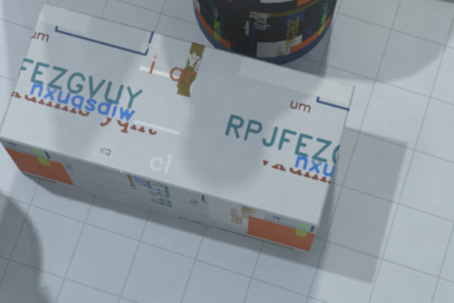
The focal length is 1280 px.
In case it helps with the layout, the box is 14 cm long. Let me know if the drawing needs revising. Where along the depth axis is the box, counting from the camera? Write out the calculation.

Physical span = 14.0 cm, as given
Opposite edges: (16, 83), (333, 170)
Span in pixels = sqrt((333 - 16)**2 + (170 - 83)**2) = 329 px
Depth = focal length * physical span / span in pixels = 1280 * 14.0 / 329 = 54.5 cm
